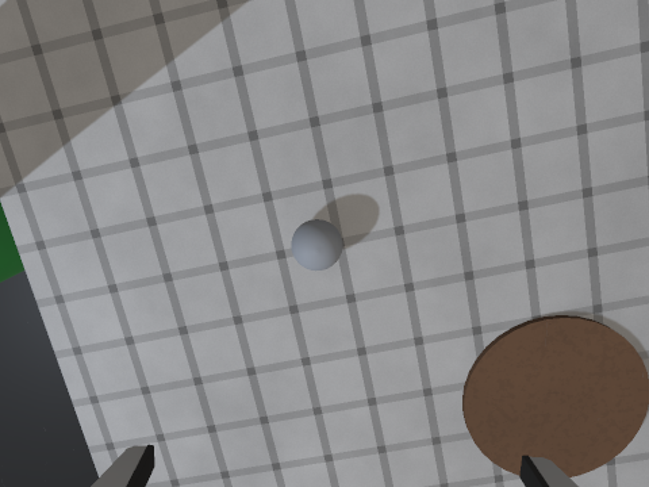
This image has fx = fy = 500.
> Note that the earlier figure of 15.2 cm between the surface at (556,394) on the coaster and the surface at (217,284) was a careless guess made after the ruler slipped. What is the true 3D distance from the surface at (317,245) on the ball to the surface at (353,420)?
11.7 cm.
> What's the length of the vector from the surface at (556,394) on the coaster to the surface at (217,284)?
20 cm.
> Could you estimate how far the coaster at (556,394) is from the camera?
28.8 cm.
